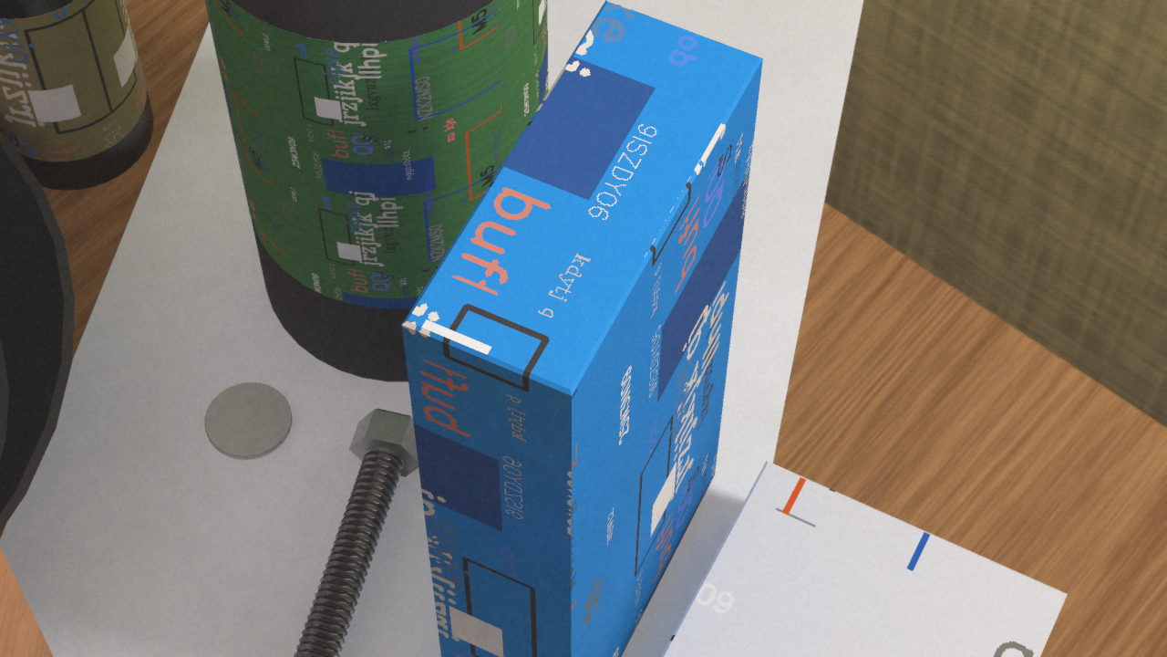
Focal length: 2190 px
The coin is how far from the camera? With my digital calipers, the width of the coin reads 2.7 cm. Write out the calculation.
True size = 2.7 cm (given)
Endpoints: (205, 421), (291, 421)
Size in the image = 291 - 205 = 86 px
Depth = focal length * true size / size in the image = 2190 * 2.7 / 86 = 68.8 cm
